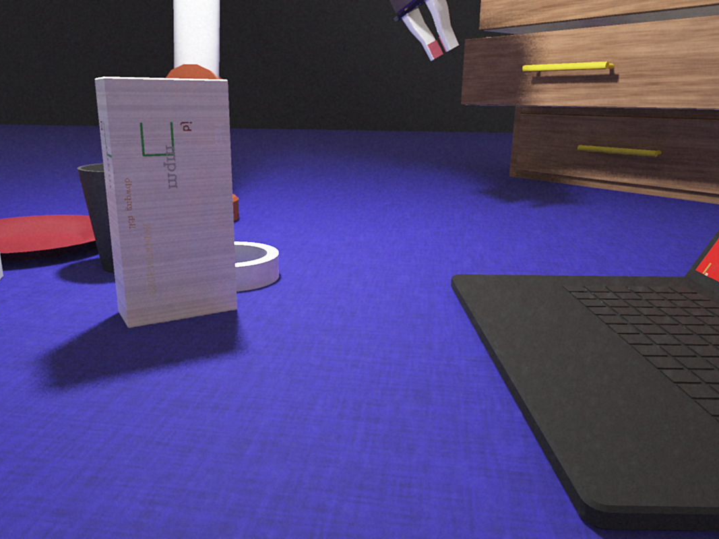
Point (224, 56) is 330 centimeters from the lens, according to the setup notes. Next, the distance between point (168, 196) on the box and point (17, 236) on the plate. 39.6 centimeters
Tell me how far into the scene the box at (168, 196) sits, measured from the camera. 44.5 centimeters
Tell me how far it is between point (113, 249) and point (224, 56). 312.3 centimeters
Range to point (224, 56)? 330 centimeters
